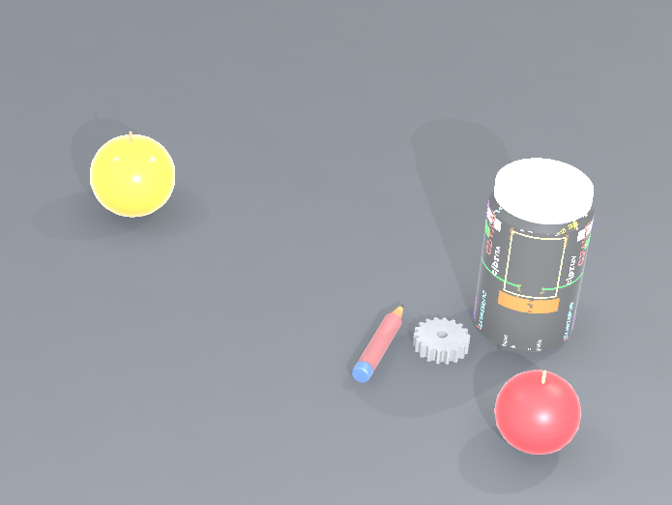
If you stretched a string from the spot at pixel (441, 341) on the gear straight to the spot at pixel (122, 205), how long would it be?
31.4 cm
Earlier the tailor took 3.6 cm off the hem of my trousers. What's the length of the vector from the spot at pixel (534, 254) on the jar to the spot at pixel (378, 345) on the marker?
14.1 cm
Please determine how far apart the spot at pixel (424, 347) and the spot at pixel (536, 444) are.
14.3 cm
